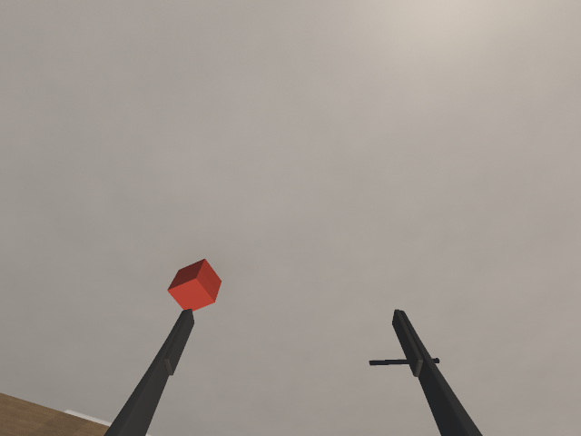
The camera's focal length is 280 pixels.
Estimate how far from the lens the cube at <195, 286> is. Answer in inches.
8.1 inches
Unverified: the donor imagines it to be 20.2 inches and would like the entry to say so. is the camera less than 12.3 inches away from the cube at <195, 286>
yes
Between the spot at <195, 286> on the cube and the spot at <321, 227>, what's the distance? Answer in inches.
4 inches
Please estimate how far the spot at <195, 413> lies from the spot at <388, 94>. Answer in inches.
14.4 inches
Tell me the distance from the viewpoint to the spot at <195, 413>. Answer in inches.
12.4 inches
